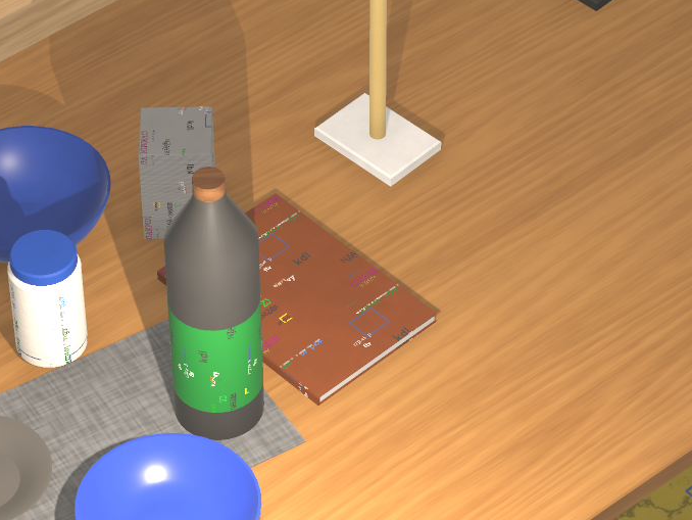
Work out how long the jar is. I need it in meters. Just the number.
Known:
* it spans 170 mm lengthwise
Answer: 0.17
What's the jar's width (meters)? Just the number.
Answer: 0.08
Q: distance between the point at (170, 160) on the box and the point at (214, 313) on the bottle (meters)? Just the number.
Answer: 0.35
